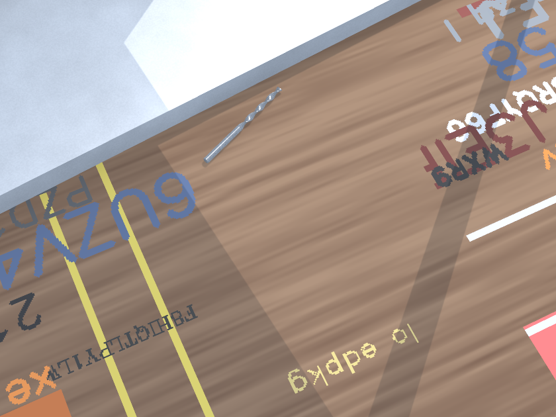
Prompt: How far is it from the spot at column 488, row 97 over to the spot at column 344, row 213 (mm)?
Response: about 96 mm

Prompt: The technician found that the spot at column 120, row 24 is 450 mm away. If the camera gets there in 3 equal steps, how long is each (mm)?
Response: 150 mm

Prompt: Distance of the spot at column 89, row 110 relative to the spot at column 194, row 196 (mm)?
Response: about 65 mm

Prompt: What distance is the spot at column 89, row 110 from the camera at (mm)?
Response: about 427 mm

